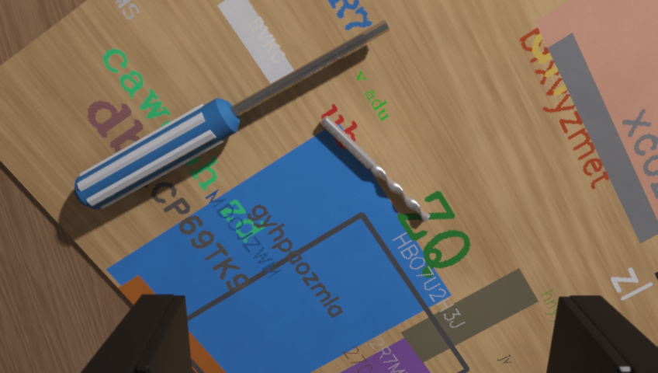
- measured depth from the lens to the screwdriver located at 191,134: 8.1 in.
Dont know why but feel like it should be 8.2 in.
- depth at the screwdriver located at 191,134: 8.1 in.
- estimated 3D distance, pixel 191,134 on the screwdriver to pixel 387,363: 6.1 in.
